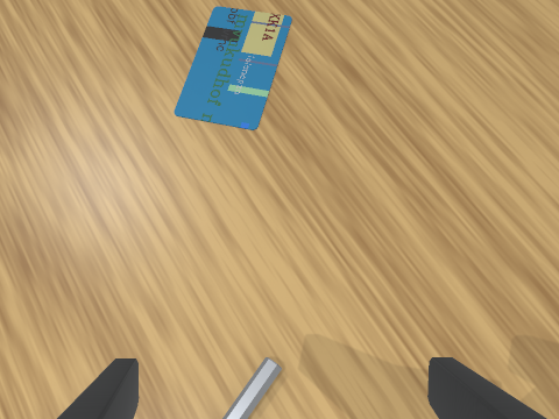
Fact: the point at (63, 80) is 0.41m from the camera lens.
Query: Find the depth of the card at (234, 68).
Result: About 0.399m
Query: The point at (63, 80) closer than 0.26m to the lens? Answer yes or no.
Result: No
